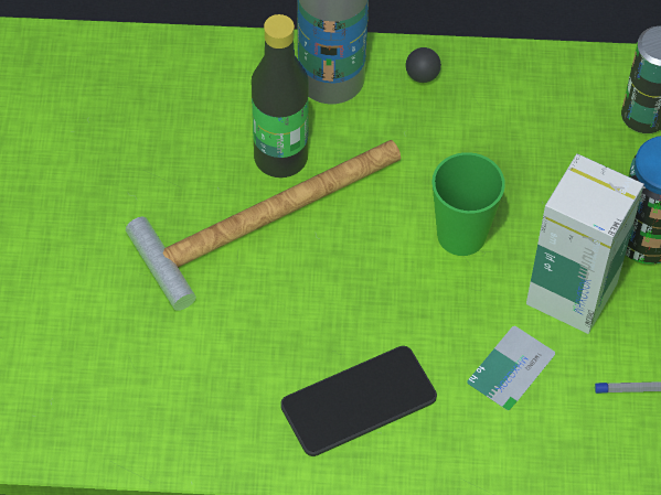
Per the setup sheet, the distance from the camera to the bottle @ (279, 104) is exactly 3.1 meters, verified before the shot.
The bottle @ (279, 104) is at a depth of 3.1 meters.
